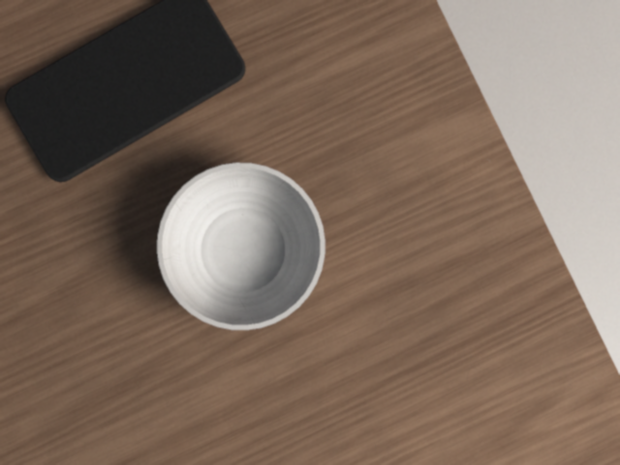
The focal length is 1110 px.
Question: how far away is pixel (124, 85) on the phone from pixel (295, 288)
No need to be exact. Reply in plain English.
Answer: Taking depth into account, pixel (124, 85) on the phone and pixel (295, 288) are 17 centimetres apart.

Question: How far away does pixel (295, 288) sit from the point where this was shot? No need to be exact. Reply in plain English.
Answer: Pixel (295, 288) has a depth from the camera of 71 centimetres.

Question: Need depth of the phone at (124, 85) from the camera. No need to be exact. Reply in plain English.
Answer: The distance from the camera to the phone at (124, 85) is 73 centimetres.

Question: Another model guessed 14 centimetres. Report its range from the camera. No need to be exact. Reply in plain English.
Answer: The z-distance from the camera to the phone at (124, 85) is 73 centimetres.

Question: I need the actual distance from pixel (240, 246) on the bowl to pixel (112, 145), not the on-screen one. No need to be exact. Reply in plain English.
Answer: Straight-line distance, pixel (240, 246) on the bowl to pixel (112, 145): 11 centimetres.

